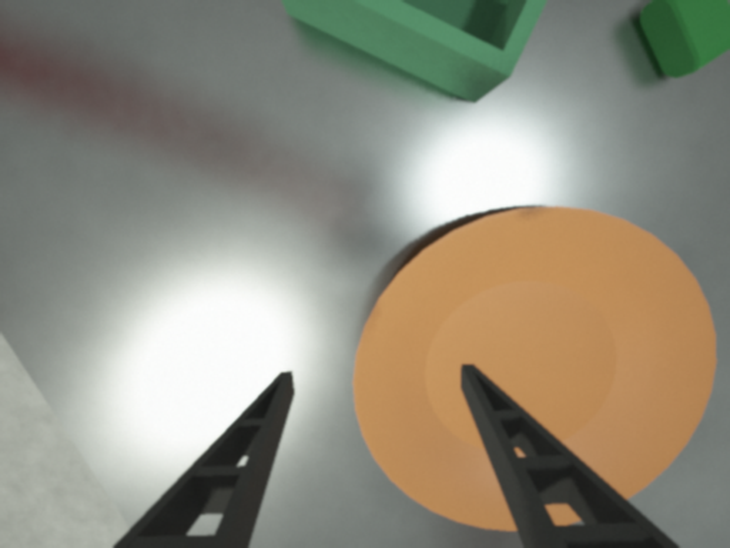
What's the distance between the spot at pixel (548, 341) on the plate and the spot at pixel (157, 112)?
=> Roughly 266 millimetres
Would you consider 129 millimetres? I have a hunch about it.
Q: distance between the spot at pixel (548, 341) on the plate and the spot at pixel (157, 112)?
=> Roughly 266 millimetres
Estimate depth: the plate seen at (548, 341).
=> Roughly 233 millimetres
